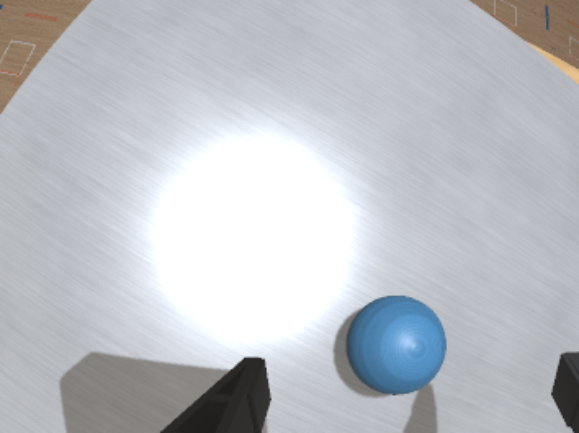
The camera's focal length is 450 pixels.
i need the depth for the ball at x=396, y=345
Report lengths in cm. About 14.8 cm.
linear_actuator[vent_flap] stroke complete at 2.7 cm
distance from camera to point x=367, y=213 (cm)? The depth is 19.8 cm.
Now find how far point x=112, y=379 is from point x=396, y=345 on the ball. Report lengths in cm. Just about 11.4 cm.
